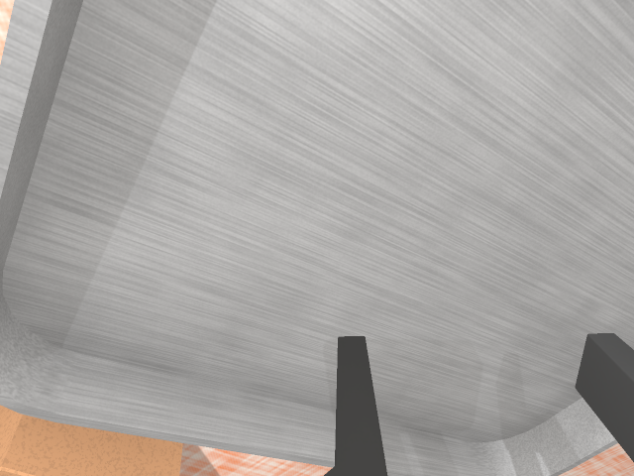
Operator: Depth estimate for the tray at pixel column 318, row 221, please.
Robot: 163 mm
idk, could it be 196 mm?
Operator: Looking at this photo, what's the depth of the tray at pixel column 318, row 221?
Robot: 163 mm
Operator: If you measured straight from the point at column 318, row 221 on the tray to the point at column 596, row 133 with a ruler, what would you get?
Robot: 101 mm
